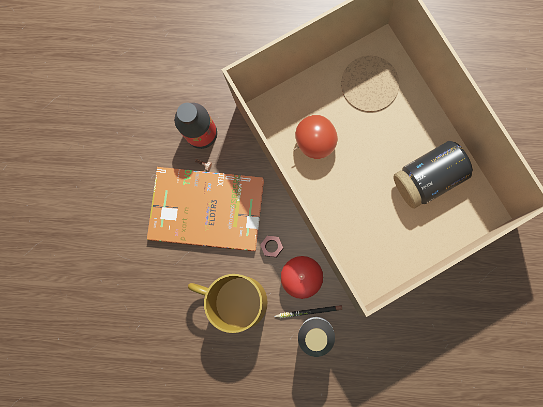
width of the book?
11.9 centimeters
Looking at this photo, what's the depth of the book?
101.9 centimeters
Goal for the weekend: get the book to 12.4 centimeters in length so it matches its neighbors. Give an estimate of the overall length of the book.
17.5 centimeters
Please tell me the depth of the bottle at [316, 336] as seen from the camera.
85.4 centimeters
